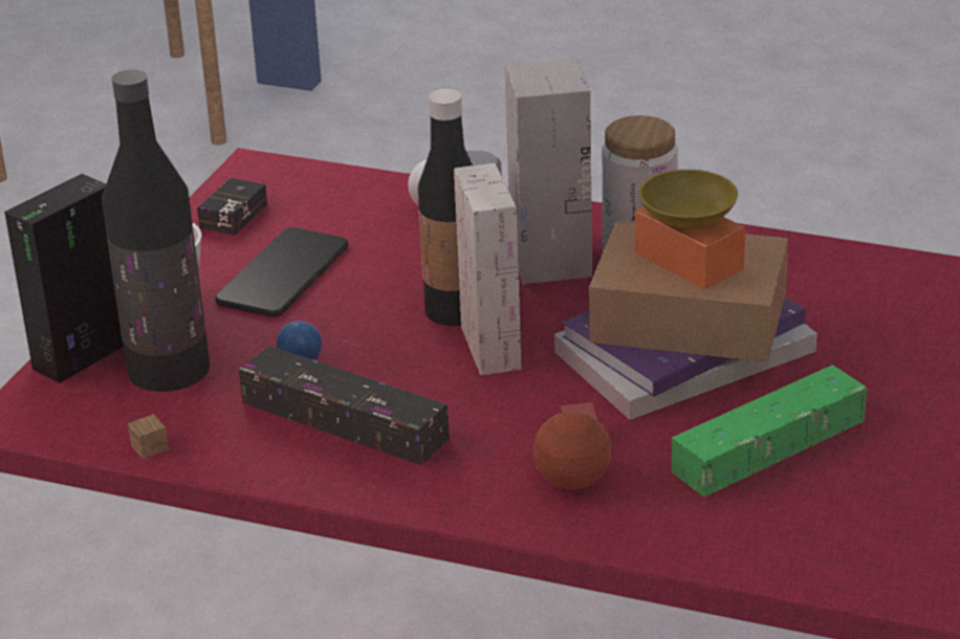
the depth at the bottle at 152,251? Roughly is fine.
1.9 m.
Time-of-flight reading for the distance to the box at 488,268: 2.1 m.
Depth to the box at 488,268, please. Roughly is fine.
2.1 m.
